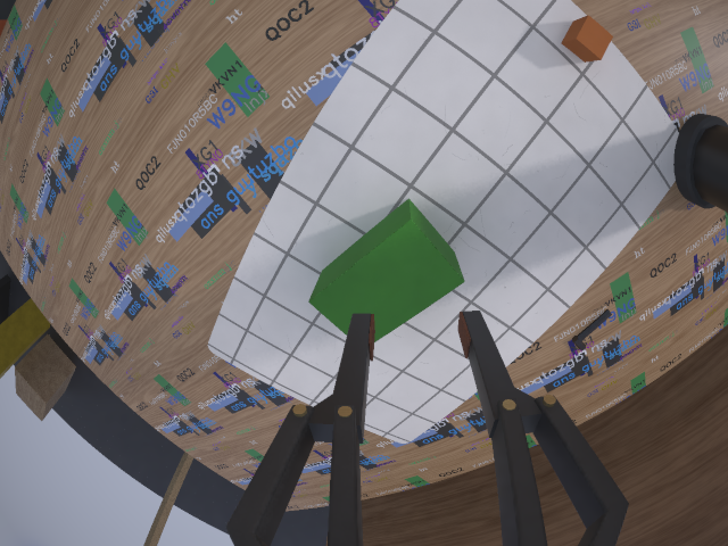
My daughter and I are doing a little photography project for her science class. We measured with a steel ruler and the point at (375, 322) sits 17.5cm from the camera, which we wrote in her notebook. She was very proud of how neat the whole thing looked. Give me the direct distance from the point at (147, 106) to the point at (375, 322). 19.8cm
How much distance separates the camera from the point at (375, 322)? 17.5cm
